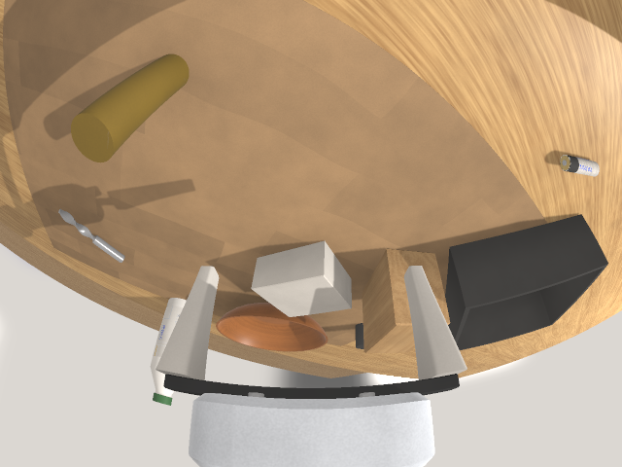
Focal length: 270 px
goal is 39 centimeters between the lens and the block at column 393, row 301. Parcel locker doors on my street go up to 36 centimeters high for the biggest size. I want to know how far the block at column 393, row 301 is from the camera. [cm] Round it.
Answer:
roughly 22 centimeters
